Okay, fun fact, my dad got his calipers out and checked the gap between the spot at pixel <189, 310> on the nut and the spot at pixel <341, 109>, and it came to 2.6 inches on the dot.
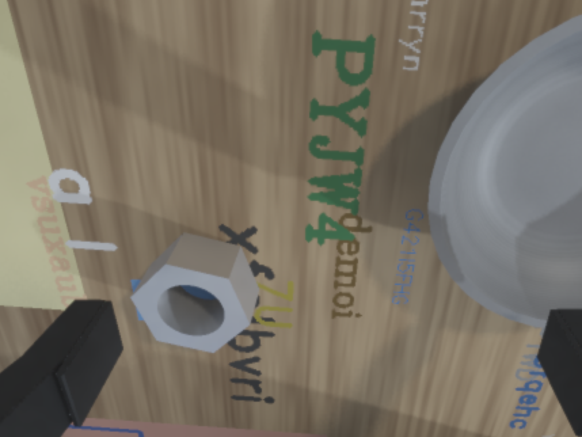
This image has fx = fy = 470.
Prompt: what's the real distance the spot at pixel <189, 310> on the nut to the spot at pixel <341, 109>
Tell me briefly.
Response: Using the given value, 2.6 inches.

